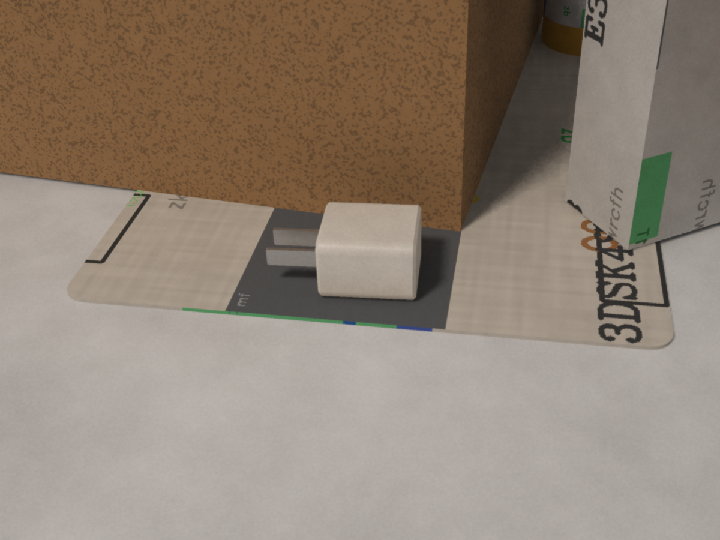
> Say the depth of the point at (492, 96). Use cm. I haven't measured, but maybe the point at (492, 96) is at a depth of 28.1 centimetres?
38.8 cm.
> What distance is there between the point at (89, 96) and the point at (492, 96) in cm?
16.1 cm.
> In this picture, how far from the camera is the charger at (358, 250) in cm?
31.1 cm.
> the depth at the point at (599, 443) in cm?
26.6 cm.
